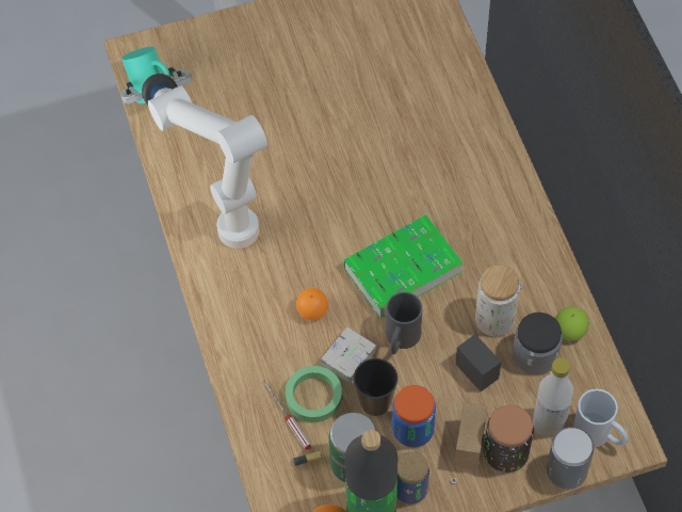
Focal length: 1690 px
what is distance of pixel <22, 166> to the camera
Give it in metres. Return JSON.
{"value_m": 4.26}
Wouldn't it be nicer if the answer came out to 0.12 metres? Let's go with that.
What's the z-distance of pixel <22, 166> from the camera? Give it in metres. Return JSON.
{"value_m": 4.26}
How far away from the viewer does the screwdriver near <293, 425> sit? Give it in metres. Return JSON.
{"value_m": 3.06}
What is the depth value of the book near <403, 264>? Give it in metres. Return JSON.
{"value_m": 3.2}
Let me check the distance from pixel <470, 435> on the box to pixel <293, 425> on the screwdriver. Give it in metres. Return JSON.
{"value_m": 0.33}
